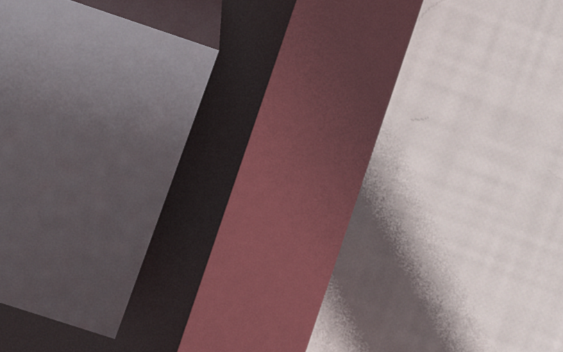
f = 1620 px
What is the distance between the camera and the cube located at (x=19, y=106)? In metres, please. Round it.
Estimated at 0.25 metres.

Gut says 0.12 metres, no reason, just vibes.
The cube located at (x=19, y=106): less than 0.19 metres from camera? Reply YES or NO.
NO

